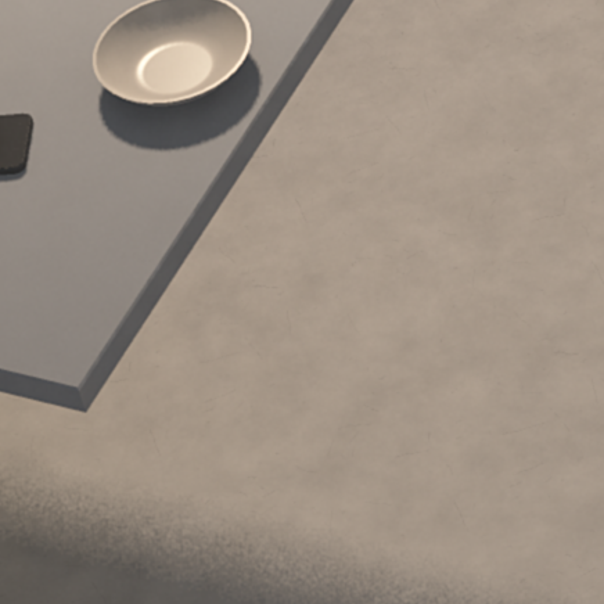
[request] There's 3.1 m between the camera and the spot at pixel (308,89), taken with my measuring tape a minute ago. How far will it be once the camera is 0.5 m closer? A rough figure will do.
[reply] 2.6 m
